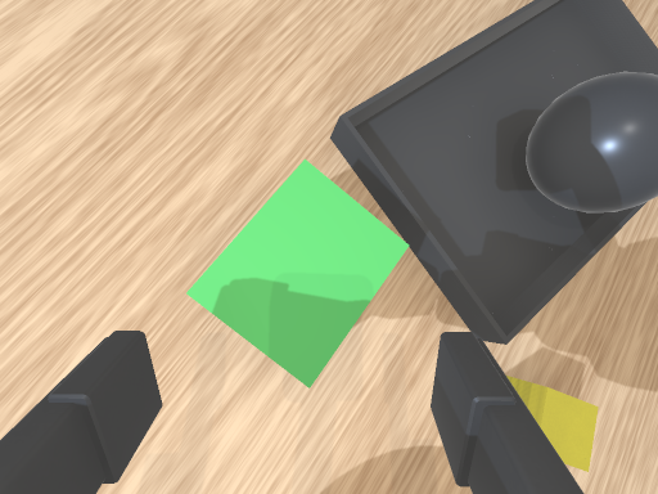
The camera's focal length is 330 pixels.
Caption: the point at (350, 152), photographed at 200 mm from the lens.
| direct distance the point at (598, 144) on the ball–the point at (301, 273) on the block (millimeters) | 167 |
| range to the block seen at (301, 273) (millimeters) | 135 |
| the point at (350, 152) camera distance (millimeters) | 200 |
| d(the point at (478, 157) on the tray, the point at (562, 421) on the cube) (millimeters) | 163 |
